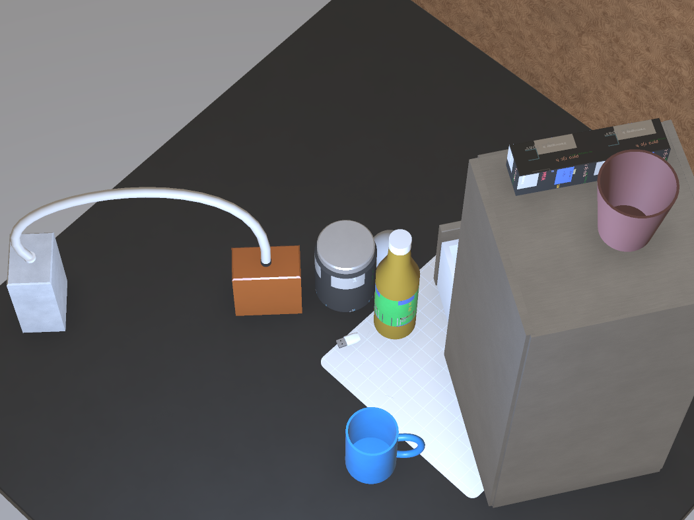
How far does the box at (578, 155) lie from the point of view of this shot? 1.91 metres.
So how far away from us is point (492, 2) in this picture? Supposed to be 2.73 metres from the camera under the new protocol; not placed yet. 2.65 metres.
